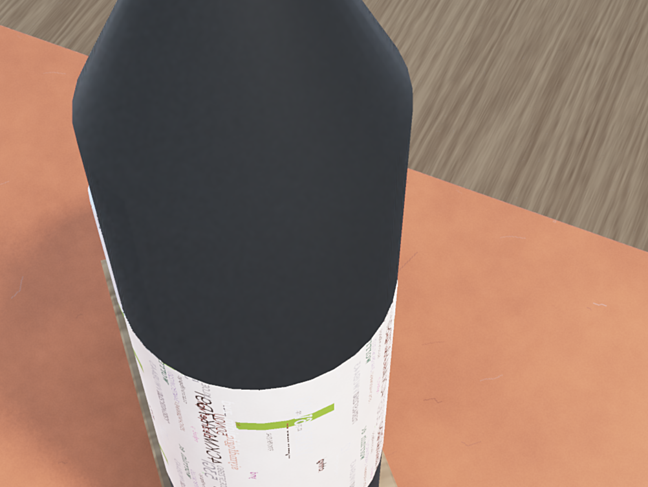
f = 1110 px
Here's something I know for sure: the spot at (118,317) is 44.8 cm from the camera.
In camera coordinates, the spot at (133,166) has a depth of 22.5 cm.
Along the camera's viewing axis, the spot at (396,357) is 50 cm out.
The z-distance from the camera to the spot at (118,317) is 44.8 cm.
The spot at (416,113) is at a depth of 165 cm.
